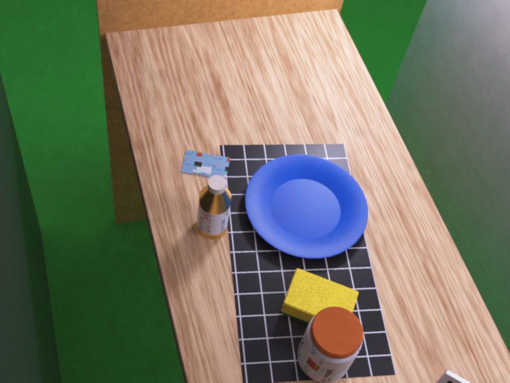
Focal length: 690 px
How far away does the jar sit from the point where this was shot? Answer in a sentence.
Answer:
The jar is at a depth of 1.02 m.
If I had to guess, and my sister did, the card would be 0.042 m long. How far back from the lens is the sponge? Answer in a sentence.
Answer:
The sponge is at a depth of 1.144 m.
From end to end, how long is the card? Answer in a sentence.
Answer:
The overall length of the card works out to 0.085 m.
